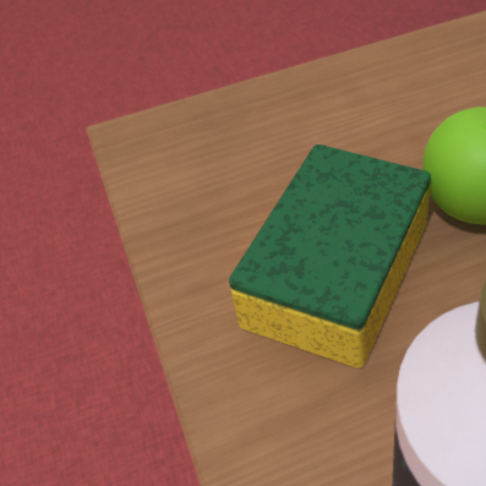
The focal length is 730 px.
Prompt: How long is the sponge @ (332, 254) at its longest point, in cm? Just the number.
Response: 10.2

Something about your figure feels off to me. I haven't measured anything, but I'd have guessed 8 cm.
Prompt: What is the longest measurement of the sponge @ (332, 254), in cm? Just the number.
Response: 10.2

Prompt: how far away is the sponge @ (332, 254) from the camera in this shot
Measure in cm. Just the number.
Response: 32.7

